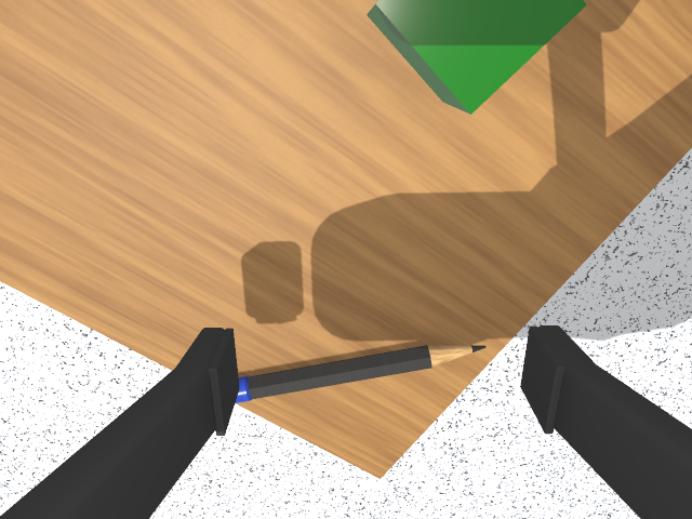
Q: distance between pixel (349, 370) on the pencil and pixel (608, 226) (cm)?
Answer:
About 10.7 centimetres
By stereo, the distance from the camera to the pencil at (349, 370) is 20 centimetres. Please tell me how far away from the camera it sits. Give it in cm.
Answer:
20 centimetres
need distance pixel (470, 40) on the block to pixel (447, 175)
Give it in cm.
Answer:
About 5.8 centimetres
